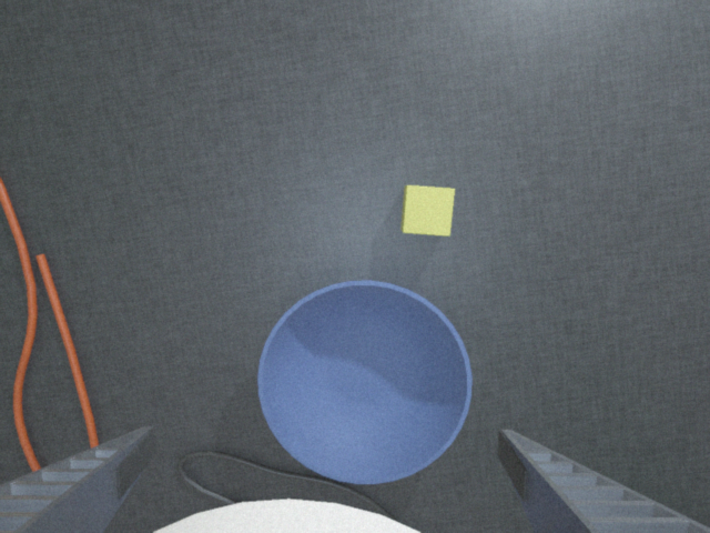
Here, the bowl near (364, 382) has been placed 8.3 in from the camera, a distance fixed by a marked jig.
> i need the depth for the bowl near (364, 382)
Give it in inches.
8.3 in
